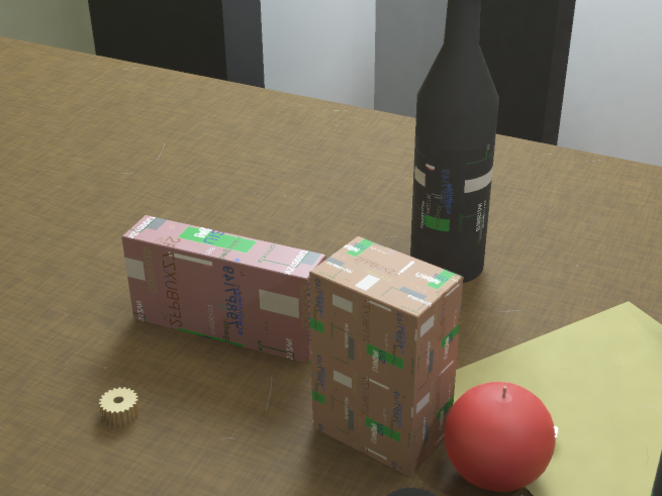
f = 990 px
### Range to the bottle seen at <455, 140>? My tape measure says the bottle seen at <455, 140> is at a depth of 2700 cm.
That 2700 cm doesn't fit this picture. I'd estimate 90.6 cm.

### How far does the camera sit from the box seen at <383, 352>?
Approximately 72.5 cm.

